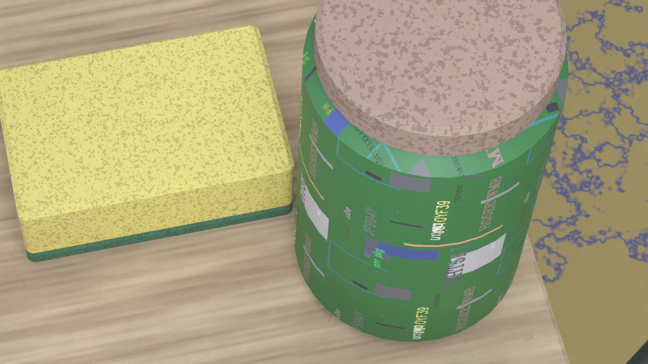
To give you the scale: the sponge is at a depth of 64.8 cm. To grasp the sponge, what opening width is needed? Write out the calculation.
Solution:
Depth = 64.8 cm (from the question)
Opposite edges: (9, 167), (282, 117)
Apparent size = sqrt((282 - 9)^2 + (167 - 117)^2) = 278 px
Focal length: about 1830 px
Physical size = depth * apparent size / focal length = 64.8 * 278 / 1830 = 9.8 cm
